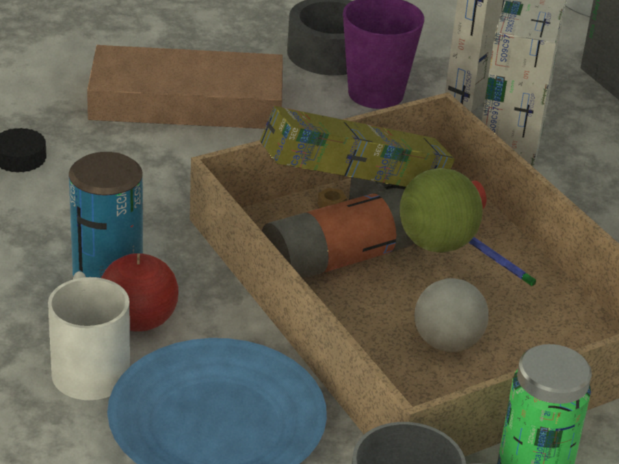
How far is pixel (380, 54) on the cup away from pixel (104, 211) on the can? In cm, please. Roughly 43 centimeters.
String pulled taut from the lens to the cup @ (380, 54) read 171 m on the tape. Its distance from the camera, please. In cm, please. It looks closer to 171 centimeters, so I'd double-check that 171 m.
